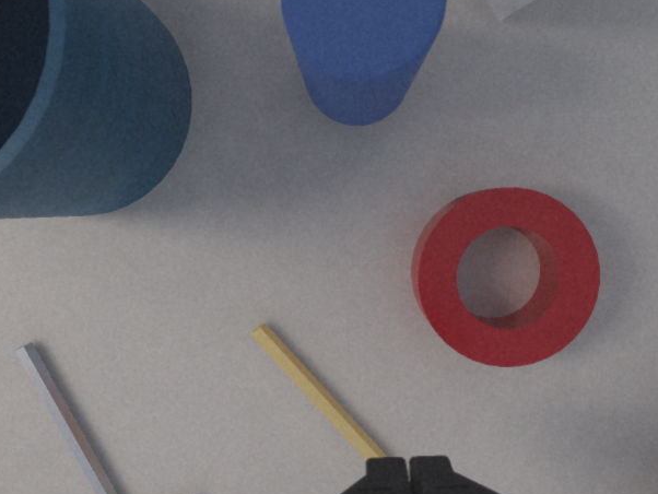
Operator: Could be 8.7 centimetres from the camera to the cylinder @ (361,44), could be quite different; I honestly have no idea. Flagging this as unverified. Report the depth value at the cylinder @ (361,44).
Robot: Estimated at 12.1 centimetres.
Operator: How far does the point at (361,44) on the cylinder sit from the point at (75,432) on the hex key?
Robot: Estimated: 16.1 centimetres.
